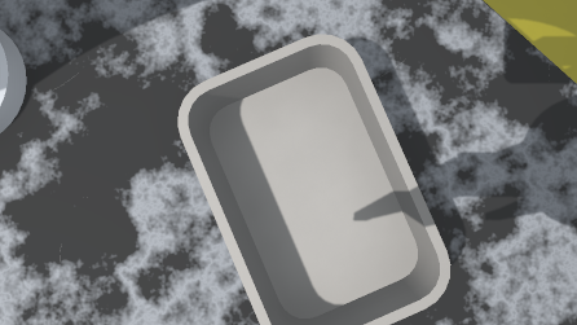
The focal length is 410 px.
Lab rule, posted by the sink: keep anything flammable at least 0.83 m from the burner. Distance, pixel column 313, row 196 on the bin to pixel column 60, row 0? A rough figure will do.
Measured point to point, pixel column 313, row 196 on the bin and pixel column 60, row 0 are 0.22 m apart.
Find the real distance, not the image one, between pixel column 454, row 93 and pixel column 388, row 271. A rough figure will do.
Measured point to point, pixel column 454, row 93 and pixel column 388, row 271 are 0.13 m apart.
